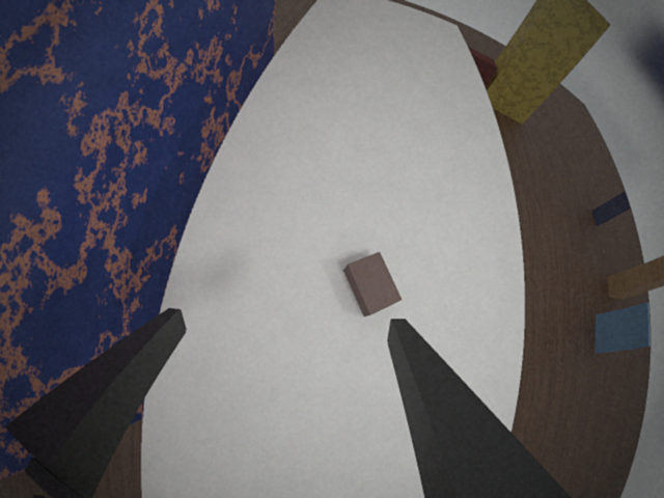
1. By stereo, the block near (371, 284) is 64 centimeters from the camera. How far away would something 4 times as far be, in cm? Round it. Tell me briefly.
That would be 256 centimeters.
